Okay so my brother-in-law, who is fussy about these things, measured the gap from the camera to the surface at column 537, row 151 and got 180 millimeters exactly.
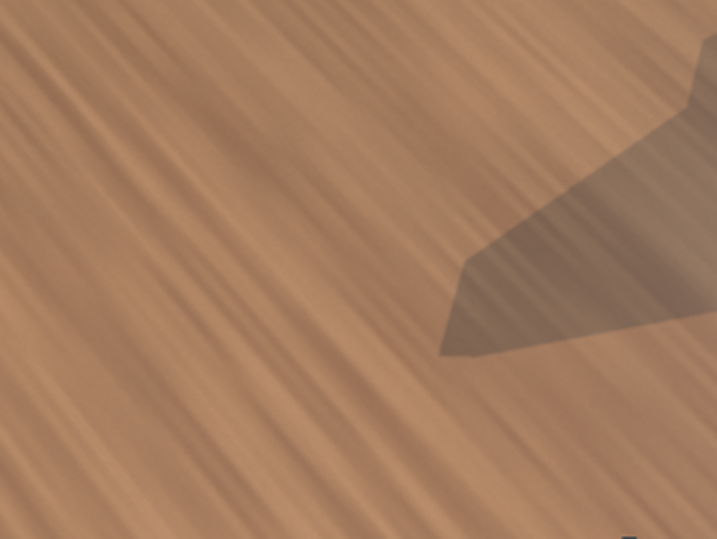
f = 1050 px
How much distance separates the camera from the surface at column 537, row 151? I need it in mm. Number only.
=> 180
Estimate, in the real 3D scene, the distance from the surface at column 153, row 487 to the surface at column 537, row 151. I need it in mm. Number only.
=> 84
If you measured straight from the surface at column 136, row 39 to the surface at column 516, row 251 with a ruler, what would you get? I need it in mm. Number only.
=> 81
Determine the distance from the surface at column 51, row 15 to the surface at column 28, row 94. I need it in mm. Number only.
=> 17
